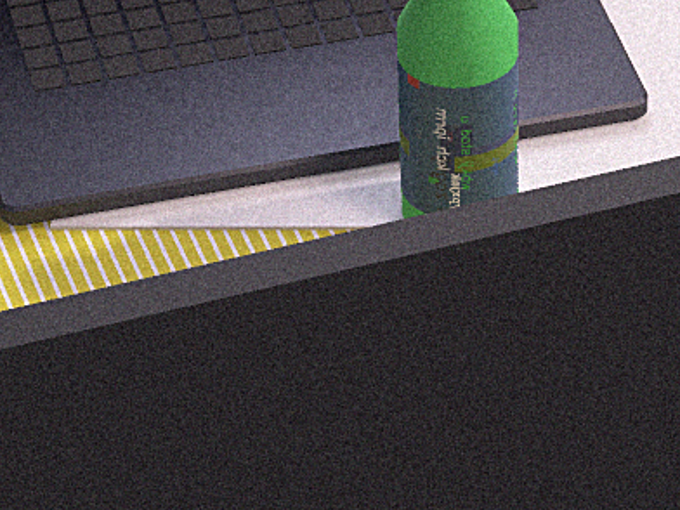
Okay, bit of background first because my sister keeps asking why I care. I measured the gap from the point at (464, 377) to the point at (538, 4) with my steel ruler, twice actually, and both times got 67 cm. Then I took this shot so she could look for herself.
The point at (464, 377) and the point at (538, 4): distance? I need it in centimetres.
67 cm
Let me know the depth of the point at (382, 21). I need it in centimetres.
216 cm
